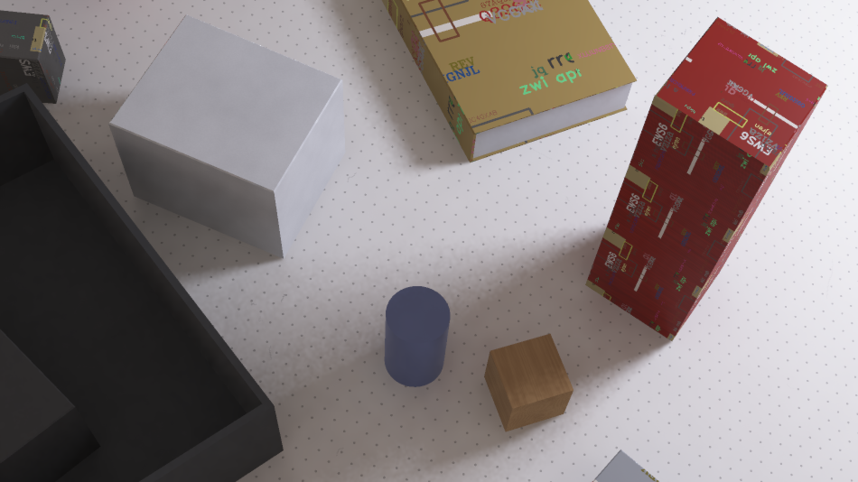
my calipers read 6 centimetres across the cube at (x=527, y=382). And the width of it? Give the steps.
Real size = 6.0 cm (given)
There's nothing to calculate: the width is 6.0 cm.
